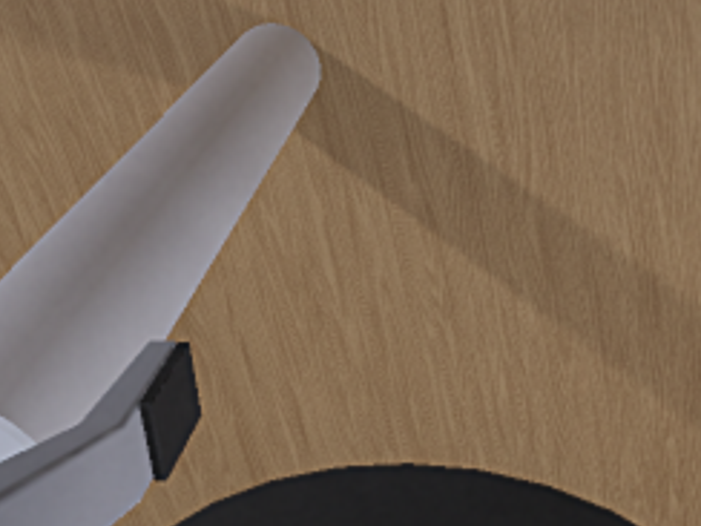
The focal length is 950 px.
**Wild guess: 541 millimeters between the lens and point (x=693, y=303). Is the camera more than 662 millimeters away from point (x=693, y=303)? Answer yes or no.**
Yes.

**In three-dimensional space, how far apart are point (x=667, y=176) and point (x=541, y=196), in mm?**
137

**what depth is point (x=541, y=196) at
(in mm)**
1017

